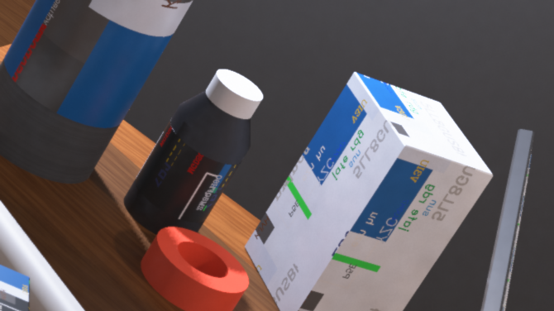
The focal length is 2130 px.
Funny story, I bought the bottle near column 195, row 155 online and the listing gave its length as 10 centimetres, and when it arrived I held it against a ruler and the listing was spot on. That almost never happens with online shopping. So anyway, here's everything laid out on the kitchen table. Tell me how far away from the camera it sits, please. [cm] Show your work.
Physical span = 10.0 cm, as given
Endpoints: (151, 231), (244, 77)
Span in the image = √((244 − 151)² + (231 − 77)²) = 180 px
Distance = focal length × physical span ÷ span in the image = 2130 × 10.0 ÷ 180 = 118.3 cm
